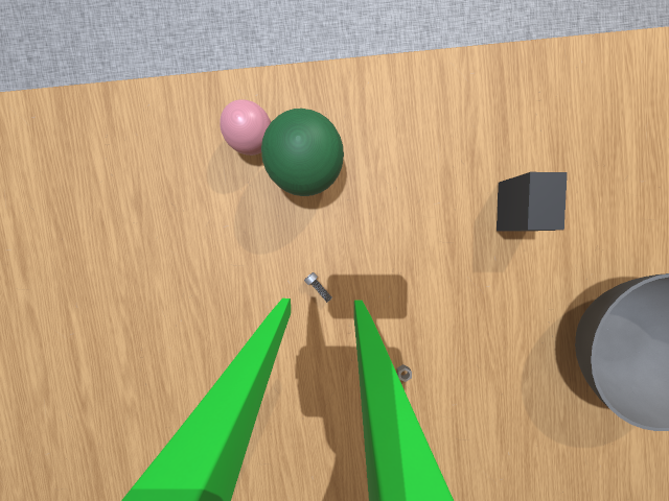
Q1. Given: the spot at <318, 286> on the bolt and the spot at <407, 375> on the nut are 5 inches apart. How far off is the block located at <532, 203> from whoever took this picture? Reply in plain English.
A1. Relative to the camera, the block located at <532, 203> sits at a depth of 8 inches.

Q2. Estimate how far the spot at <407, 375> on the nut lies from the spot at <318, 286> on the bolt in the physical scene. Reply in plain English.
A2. As the crow flies, the spot at <318, 286> on the bolt to the spot at <407, 375> on the nut is 5 inches.

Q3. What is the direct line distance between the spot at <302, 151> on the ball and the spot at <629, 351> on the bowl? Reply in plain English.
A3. The Euclidean distance from the spot at <302, 151> on the ball to the spot at <629, 351> on the bowl measures 15 inches.

